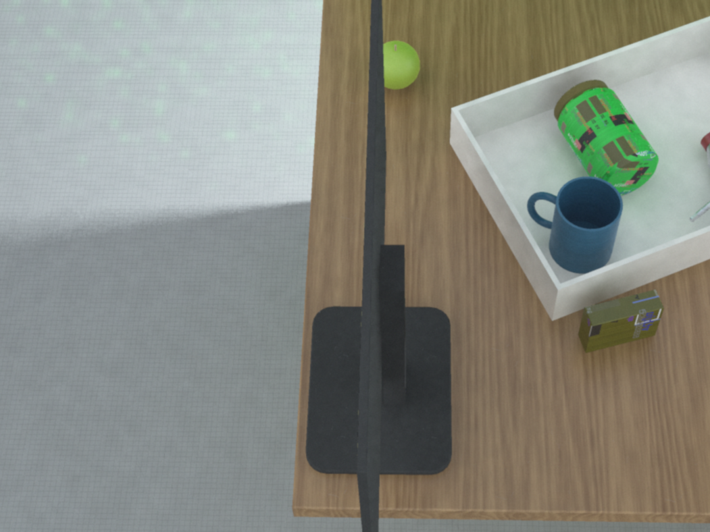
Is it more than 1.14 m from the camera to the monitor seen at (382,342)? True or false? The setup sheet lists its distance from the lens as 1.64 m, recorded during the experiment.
True.
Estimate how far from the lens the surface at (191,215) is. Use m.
The depth is 3.03 m.
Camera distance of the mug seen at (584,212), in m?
That's 1.93 m.
